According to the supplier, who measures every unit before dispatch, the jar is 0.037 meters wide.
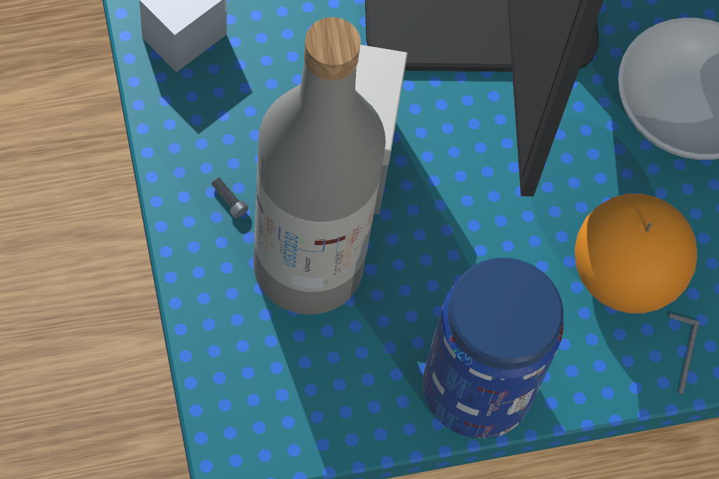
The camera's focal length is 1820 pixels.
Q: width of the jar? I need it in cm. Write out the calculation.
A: Actual span = 3.7 cm (as stated)
Answer: 3.7 cm
